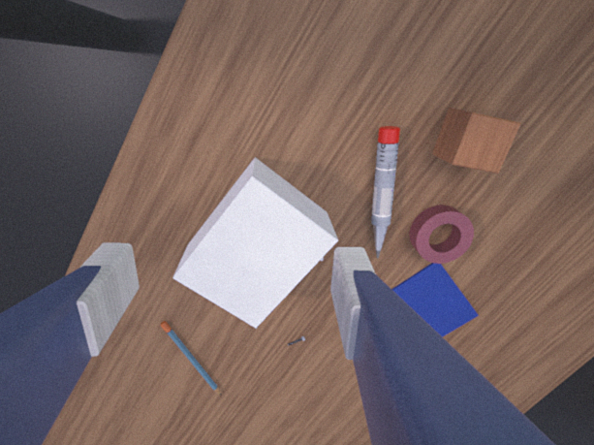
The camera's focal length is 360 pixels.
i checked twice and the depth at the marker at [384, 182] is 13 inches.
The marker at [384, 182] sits 13 inches from the camera.
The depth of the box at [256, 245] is 11.5 inches.
